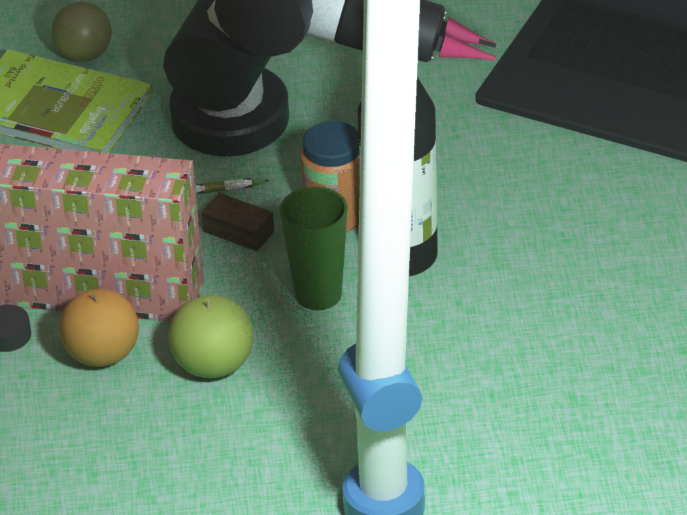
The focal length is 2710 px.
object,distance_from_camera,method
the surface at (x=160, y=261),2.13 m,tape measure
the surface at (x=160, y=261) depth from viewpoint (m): 2.13
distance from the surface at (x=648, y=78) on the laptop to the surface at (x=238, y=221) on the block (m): 0.4
